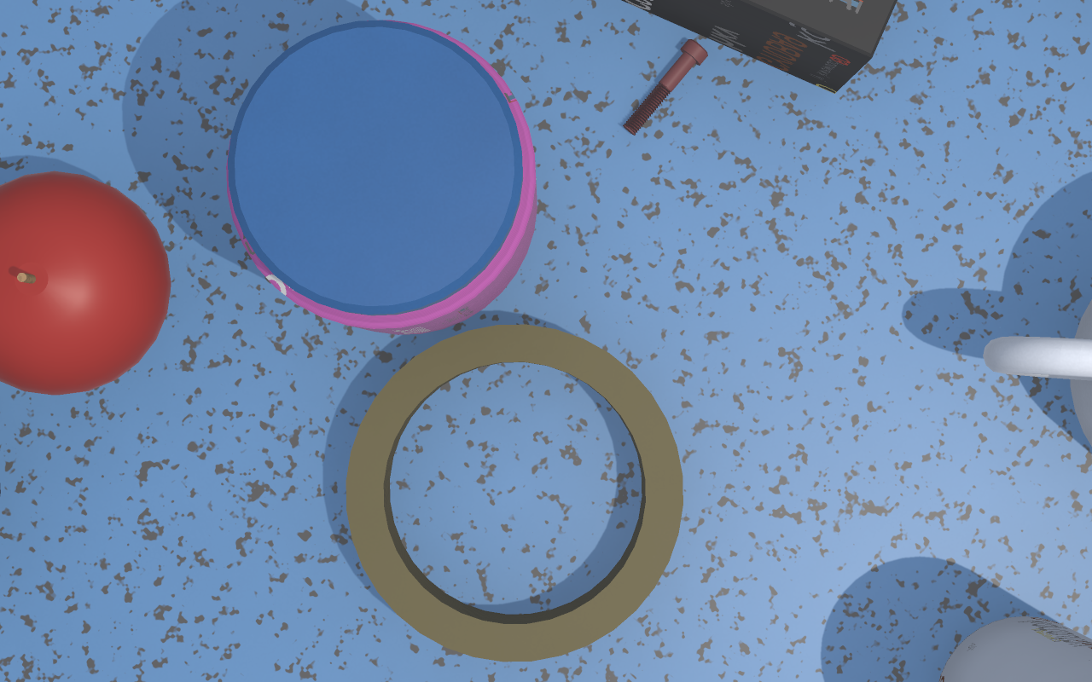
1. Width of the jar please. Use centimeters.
roughly 7.8 cm
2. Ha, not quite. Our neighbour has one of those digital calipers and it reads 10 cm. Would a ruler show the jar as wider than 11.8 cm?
no
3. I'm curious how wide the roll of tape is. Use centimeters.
roughly 12.5 cm
